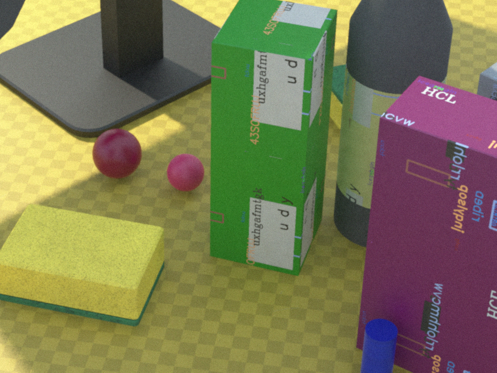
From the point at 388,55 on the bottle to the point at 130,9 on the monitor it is 0.332 m.
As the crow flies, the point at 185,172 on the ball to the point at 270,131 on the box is 0.155 m.
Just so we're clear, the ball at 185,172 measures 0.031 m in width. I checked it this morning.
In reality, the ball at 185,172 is 0.031 m wide.
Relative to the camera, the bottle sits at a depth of 0.895 m.
